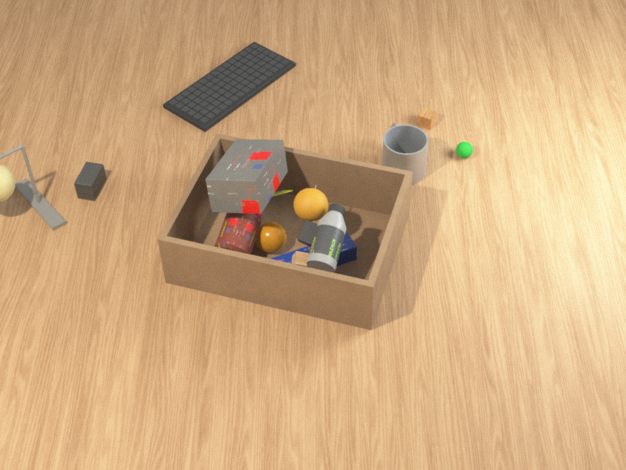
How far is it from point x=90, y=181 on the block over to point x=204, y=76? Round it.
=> 0.4 m
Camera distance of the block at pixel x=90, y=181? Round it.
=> 2 m
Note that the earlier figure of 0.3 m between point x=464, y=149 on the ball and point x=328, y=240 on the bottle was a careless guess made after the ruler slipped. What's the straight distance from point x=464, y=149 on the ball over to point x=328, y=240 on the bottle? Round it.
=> 0.5 m
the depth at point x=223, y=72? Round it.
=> 2.3 m
